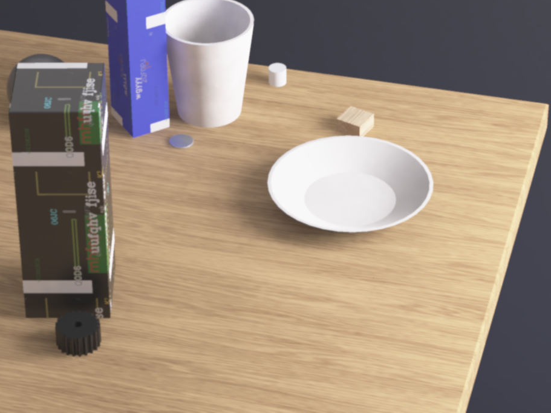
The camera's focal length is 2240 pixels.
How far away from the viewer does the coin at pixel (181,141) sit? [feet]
6.8
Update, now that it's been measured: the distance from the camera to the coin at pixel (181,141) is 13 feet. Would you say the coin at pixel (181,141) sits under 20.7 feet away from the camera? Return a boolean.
true
